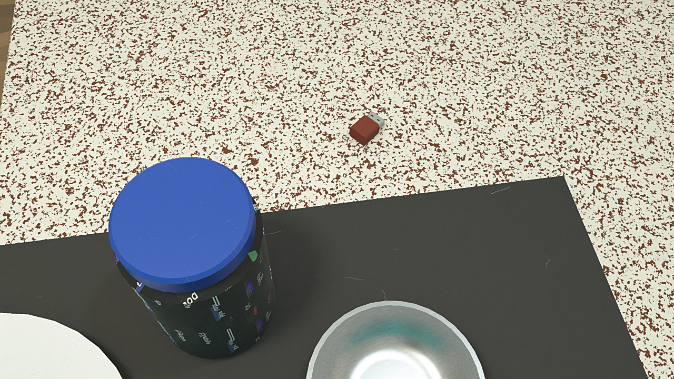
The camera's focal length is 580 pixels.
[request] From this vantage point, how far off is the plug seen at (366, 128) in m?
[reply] Its depth is about 0.452 m.
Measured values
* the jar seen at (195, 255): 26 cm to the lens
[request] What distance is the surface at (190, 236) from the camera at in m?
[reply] The camera is 0.265 m from the surface at (190, 236).
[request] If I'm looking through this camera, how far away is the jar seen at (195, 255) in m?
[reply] That's 0.26 m.
